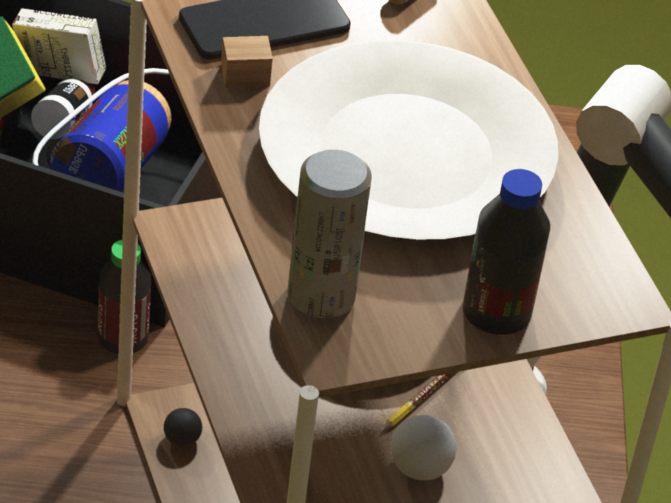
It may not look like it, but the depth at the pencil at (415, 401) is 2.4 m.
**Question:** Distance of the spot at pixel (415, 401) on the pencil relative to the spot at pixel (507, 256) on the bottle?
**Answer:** Straight line: 0.43 m.

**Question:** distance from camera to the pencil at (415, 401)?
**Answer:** The answer is 2.4 m.

